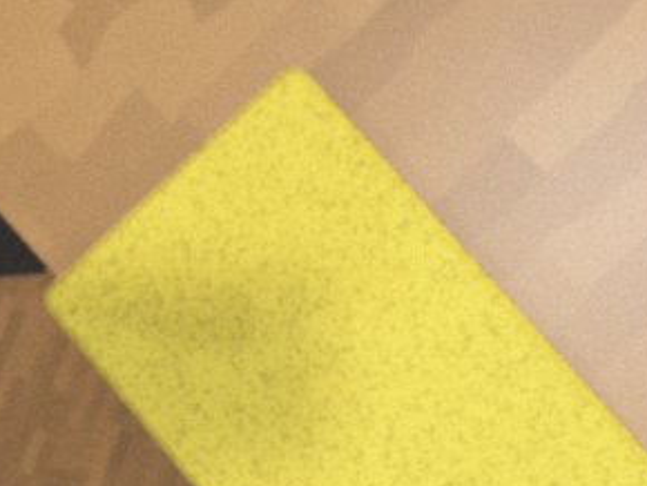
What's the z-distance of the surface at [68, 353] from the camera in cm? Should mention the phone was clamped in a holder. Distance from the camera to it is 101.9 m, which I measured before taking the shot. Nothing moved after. It looks closer to 101.9 cm, so I'd double-check that 101.9 m.
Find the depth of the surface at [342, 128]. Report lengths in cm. 20.8 cm
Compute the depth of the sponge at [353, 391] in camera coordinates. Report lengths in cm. 20.8 cm
